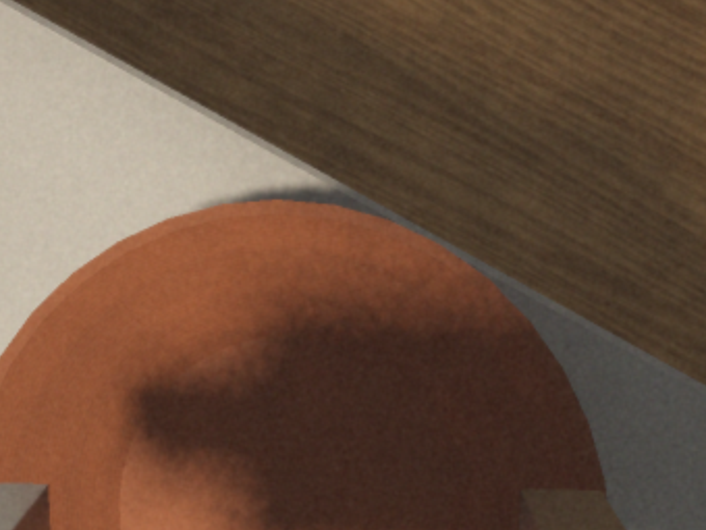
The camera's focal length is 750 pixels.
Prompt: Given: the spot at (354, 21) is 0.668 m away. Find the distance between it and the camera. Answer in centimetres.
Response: 66.8 cm

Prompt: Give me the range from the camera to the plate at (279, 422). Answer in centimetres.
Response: 13.6 cm

